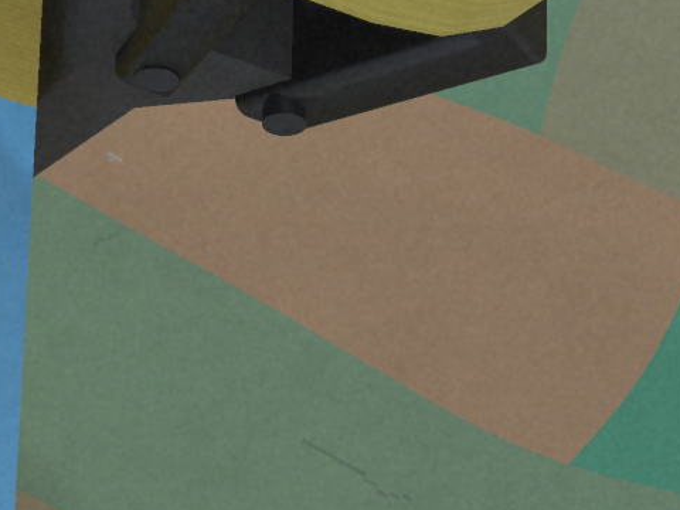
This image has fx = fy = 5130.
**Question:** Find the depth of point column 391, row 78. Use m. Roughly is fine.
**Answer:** 0.51 metres from the camera.

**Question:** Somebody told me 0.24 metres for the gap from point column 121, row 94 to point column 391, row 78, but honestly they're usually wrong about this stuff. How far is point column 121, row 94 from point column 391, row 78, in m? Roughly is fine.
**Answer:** That's roughly 0.03 metres.

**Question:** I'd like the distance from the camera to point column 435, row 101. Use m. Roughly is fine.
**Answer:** It's about 0.66 metres away.

